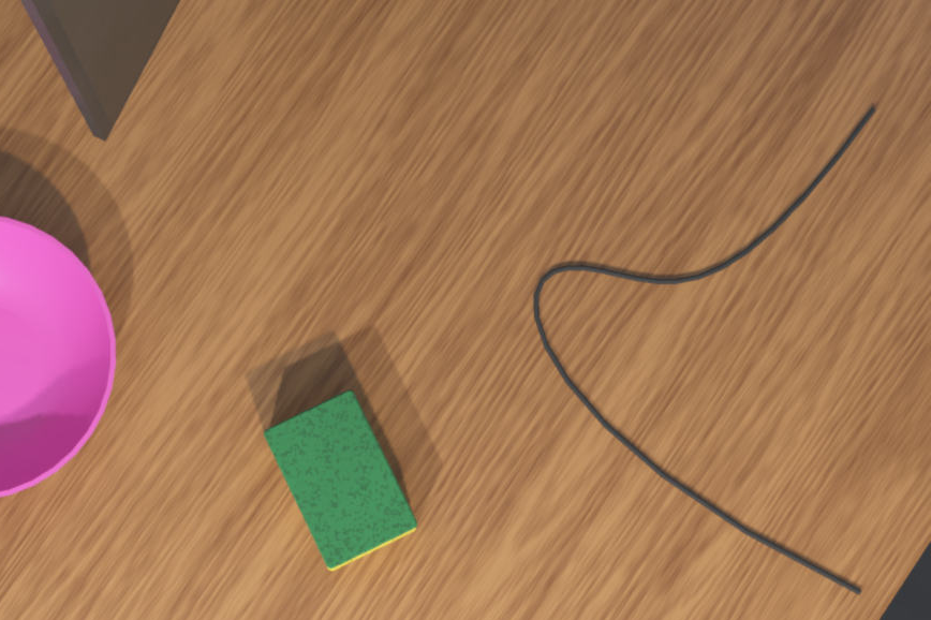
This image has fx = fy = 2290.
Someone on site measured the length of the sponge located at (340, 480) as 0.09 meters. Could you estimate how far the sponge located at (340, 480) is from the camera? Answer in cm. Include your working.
Actual span ≈ 9.0 cm (your figure)
Opposite edges: (306, 409), (374, 549)
Span in pixels = √((374 − 306)² + (549 − 409)²) = 156 px
Depth = focal length × actual span / span in pixels = 2290 × 9.0 / 156 = 132.1 cm
